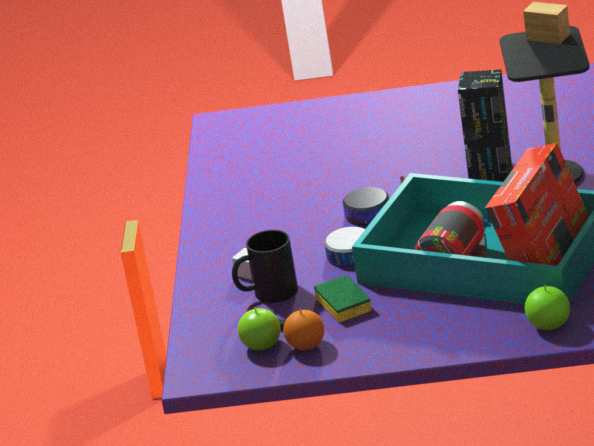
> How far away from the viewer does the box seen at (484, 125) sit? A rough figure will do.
Approx. 3.9 m.
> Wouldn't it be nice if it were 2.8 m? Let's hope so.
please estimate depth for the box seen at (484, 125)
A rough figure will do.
Approx. 3.9 m.
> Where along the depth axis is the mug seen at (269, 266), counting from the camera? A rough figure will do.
Approx. 3.7 m.
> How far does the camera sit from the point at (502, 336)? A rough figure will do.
Approx. 3.5 m.
